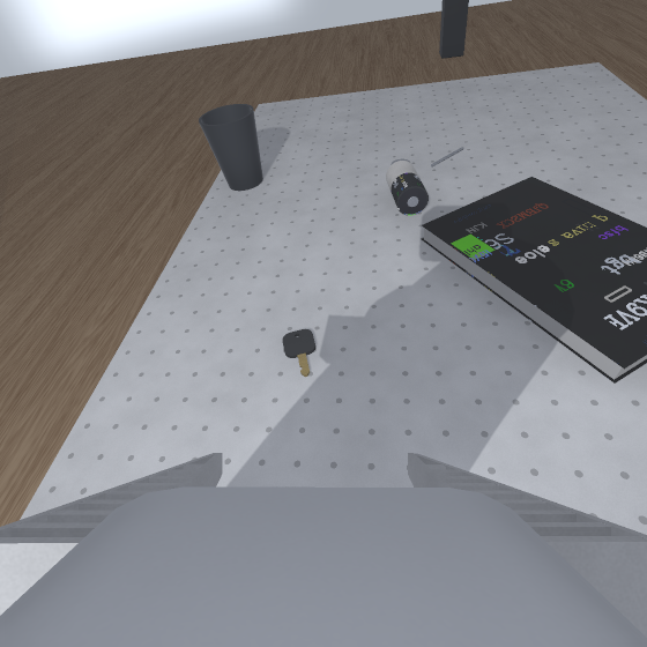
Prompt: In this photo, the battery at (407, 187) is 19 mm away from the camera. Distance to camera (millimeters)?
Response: About 402 mm, going by the photo. Is 19 mm a typo?

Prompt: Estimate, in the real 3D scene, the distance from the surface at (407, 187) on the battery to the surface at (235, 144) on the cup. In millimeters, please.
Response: 212 mm.

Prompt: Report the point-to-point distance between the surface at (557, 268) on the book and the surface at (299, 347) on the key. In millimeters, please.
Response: 212 mm.

